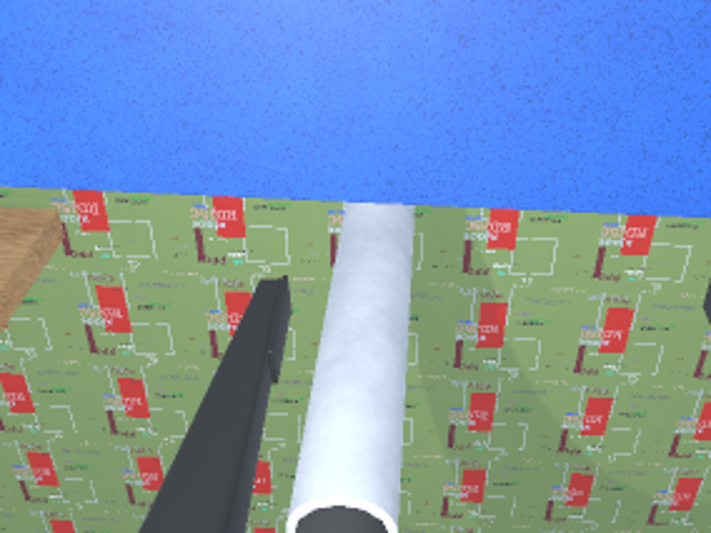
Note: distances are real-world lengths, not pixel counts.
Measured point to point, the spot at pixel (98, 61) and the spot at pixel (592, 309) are 129 centimetres apart.
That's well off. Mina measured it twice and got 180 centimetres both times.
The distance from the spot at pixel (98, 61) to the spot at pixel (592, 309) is 180 centimetres.
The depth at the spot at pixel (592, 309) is 219 centimetres.
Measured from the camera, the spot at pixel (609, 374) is 234 centimetres away.
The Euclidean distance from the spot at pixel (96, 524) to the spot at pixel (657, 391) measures 196 centimetres.
